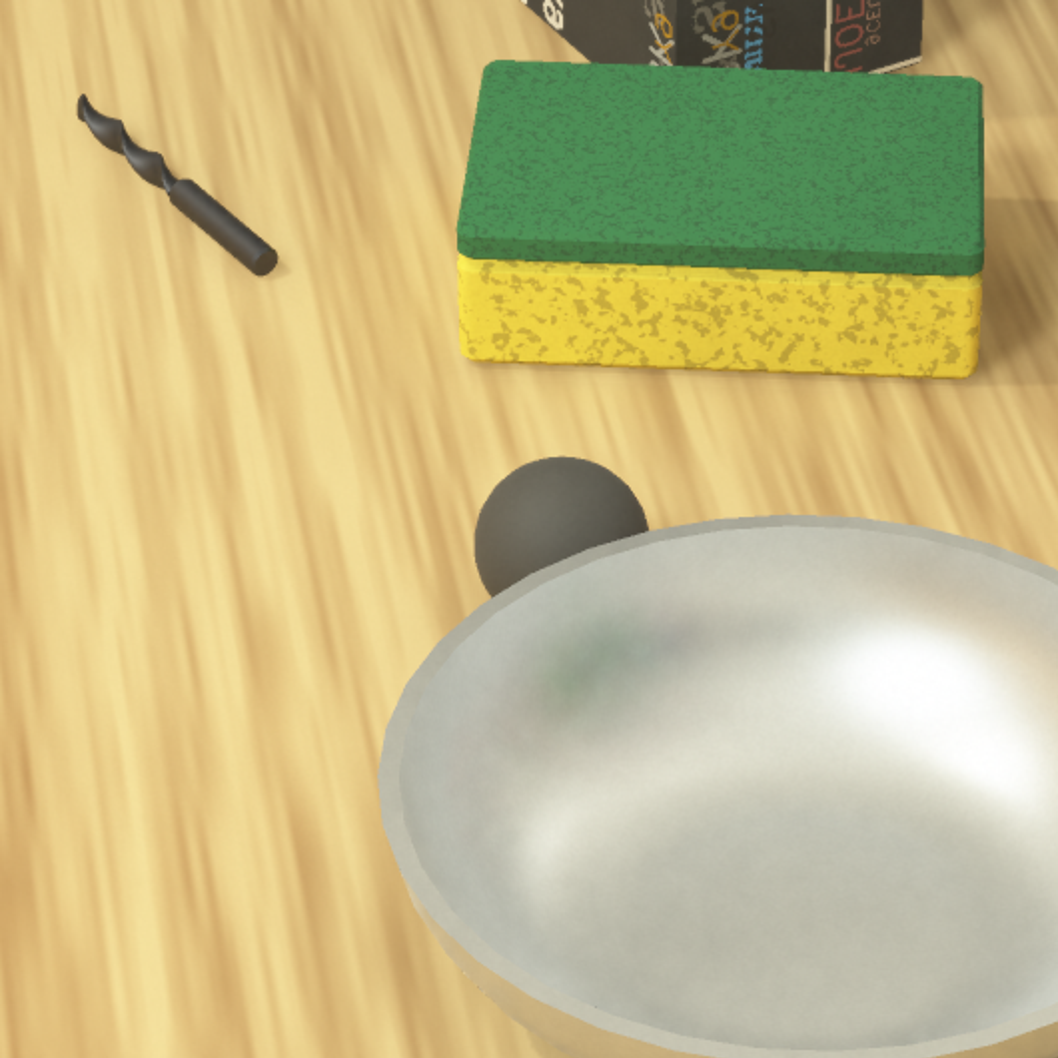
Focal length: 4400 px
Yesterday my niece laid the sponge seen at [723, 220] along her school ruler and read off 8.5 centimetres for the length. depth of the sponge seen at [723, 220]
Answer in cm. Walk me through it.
True size = 8.5 cm (your figure)
Edge pixels: (460, 210), (983, 228)
Apparent size = √((983 − 460)² + (228 − 210)²) = 523 px
Distance = focal length × true size ÷ apparent size = 4400 × 8.5 ÷ 523 = 71.5 cm
